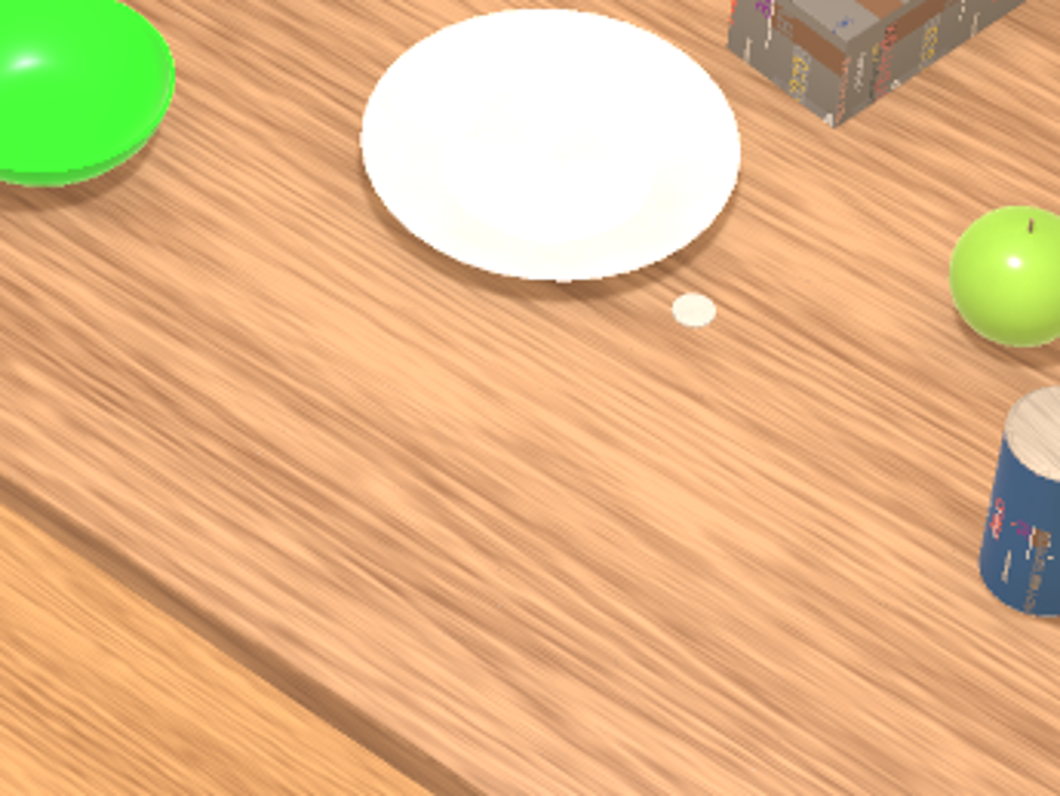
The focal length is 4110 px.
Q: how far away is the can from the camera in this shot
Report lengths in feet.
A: 7
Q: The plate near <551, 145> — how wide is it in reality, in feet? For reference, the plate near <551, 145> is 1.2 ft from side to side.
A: 1.2
